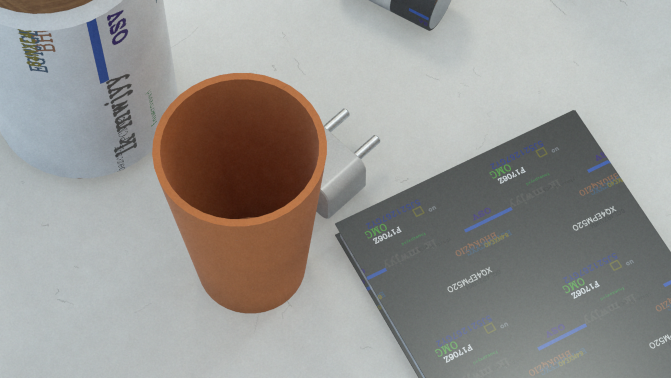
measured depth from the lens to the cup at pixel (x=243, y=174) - 80 centimeters.
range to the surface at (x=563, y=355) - 79 centimeters.
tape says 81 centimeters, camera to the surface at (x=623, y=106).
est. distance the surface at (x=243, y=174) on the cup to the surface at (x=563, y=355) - 15 centimeters.
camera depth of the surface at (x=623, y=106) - 81 centimeters.
